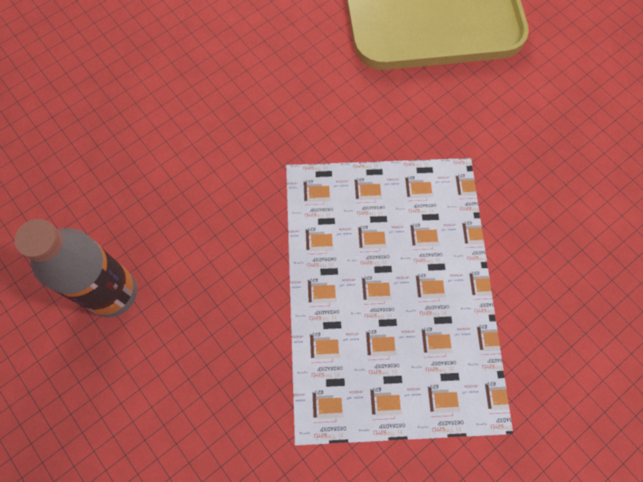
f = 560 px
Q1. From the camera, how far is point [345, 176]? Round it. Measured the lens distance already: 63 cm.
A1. 63 cm

